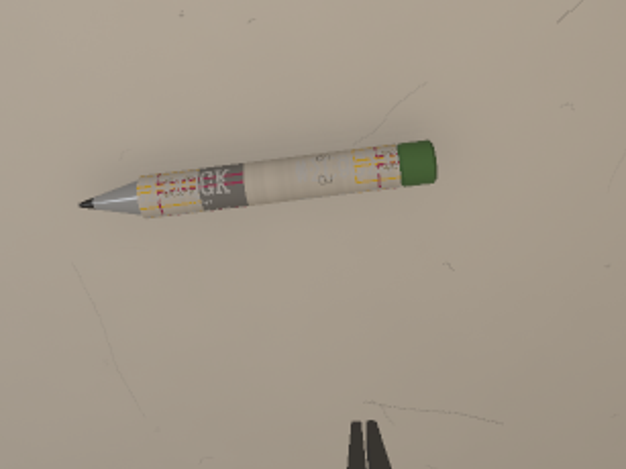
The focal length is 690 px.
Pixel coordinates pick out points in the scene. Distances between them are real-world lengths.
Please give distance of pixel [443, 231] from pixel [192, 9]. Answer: 104 mm
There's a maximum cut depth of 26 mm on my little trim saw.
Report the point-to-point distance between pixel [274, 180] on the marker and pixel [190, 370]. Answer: 89 mm
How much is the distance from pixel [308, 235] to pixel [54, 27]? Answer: 98 mm
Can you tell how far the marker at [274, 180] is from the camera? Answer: 199 mm
